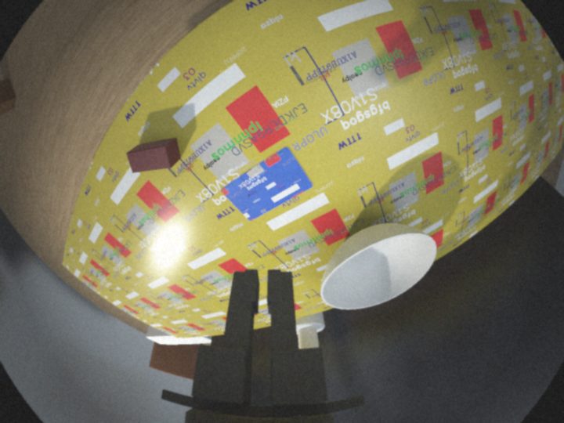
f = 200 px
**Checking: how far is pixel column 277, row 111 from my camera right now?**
approx. 16.1 cm

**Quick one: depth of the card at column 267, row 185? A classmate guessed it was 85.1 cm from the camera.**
approx. 20.6 cm

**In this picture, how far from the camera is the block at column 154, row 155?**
approx. 15.1 cm

